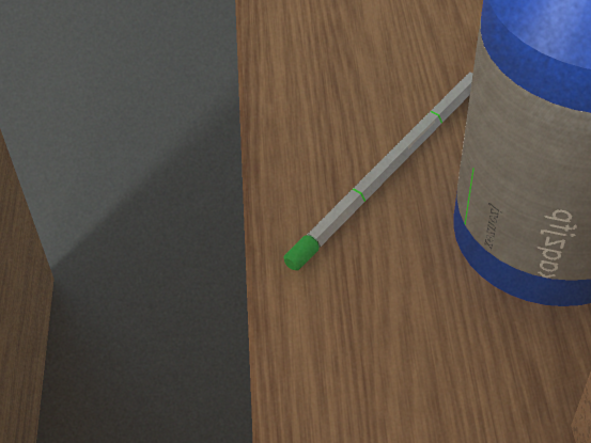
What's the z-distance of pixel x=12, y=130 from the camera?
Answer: It's roughly 154.2 cm from the lens.
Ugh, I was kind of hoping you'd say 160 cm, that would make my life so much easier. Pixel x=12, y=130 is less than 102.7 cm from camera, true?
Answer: No
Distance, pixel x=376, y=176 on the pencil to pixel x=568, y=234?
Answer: approx 8.3 cm
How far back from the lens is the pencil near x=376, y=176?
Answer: That's 37.6 cm.
